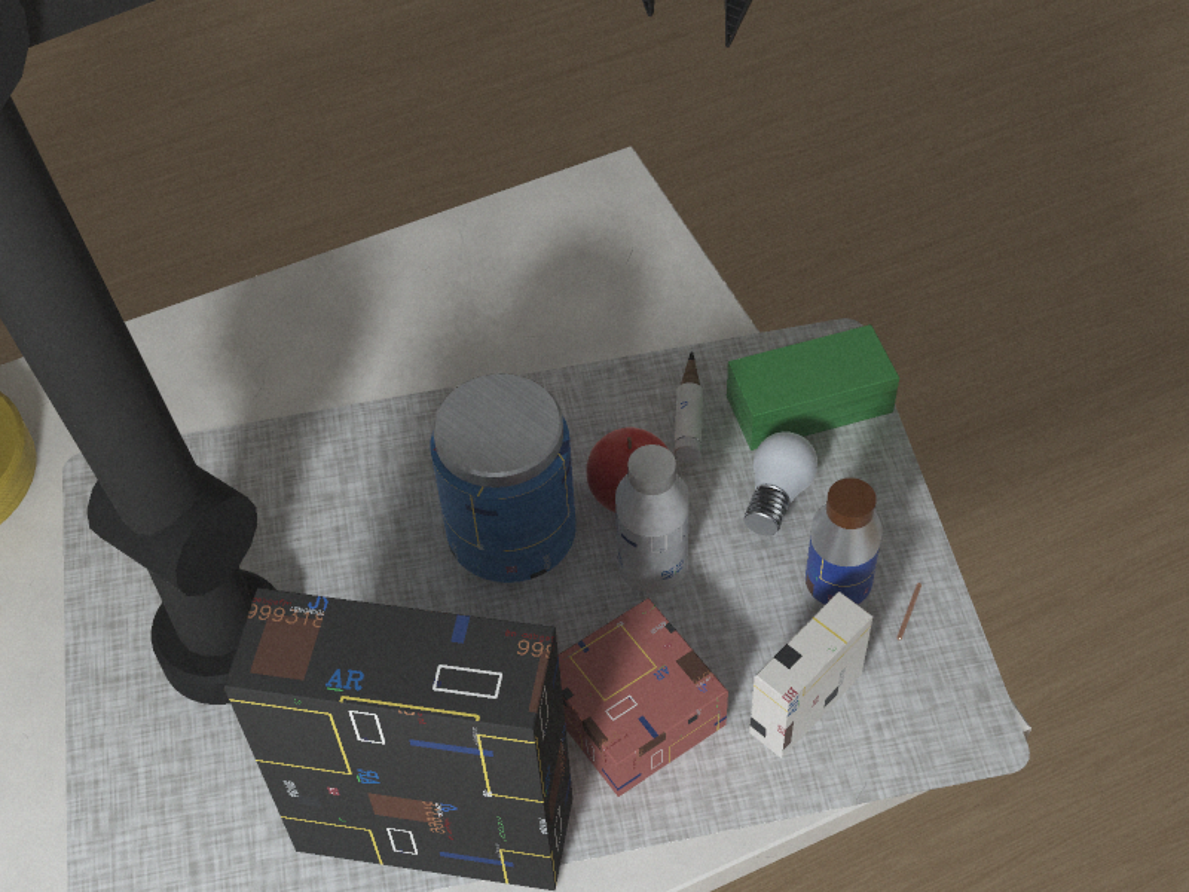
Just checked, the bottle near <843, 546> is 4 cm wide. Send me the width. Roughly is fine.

4 cm

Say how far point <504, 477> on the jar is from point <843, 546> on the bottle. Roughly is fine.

21 cm

